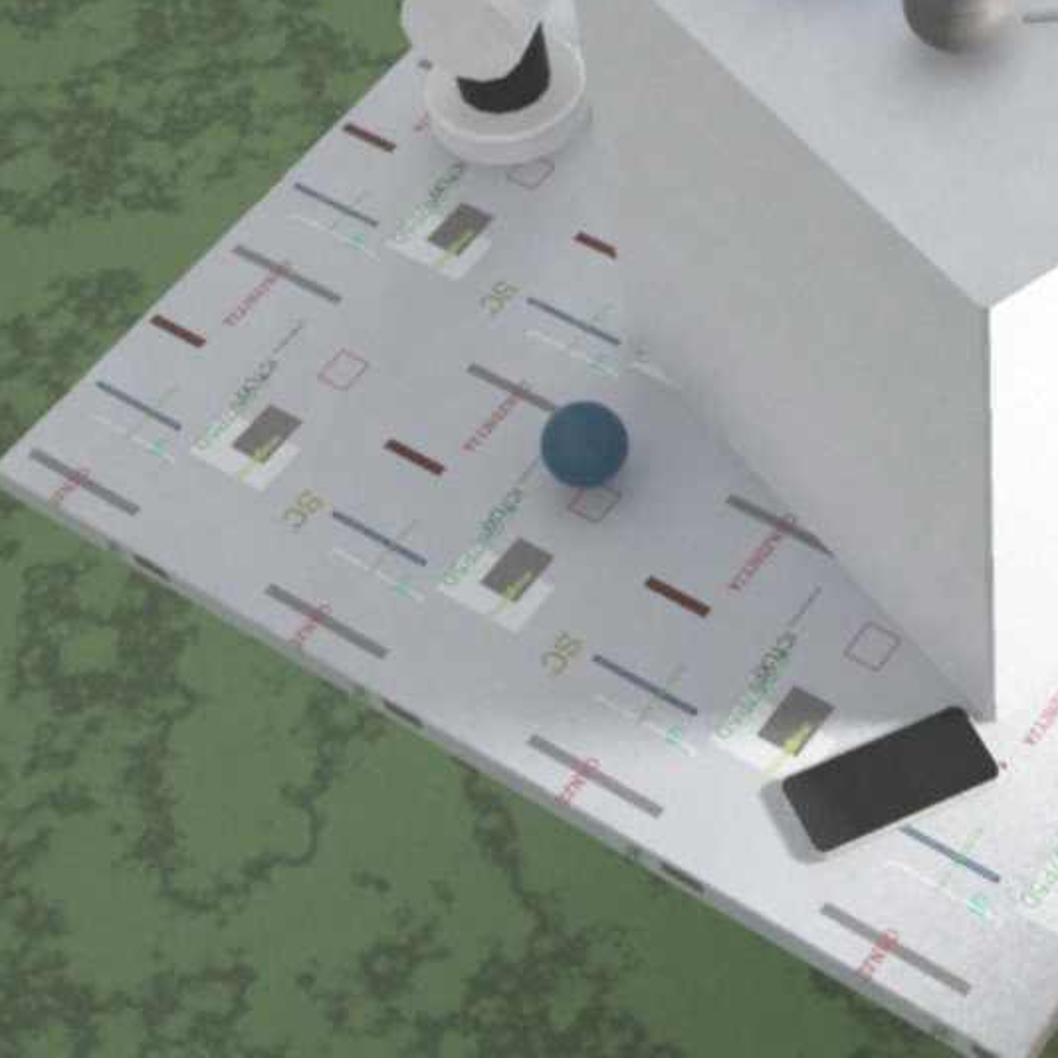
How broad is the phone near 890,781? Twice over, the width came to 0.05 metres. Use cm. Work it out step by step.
Physical span = 5.0 cm (given)
No estimate is needed, so the answer is 5.0 cm.
